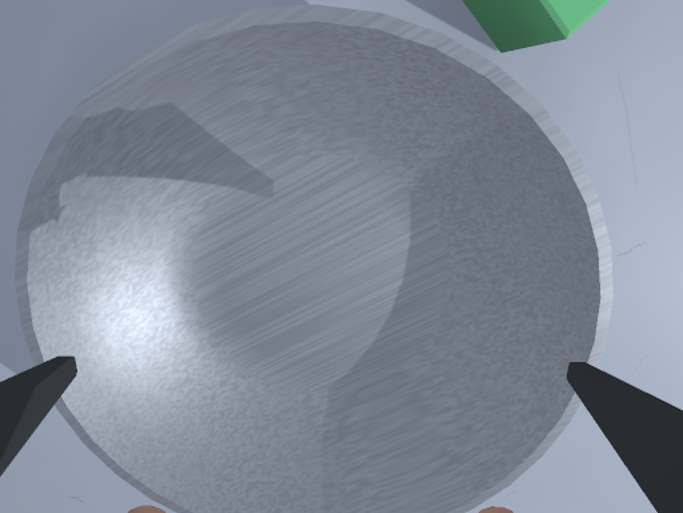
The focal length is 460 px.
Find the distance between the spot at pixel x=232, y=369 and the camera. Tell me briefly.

That's 15.7cm.

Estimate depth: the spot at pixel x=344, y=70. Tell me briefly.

Estimated at 10.8cm.

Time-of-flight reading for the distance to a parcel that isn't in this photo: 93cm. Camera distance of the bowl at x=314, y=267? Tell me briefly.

Maybe 14.6cm.

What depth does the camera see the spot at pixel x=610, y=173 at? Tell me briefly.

I'd estimate 13.9cm.

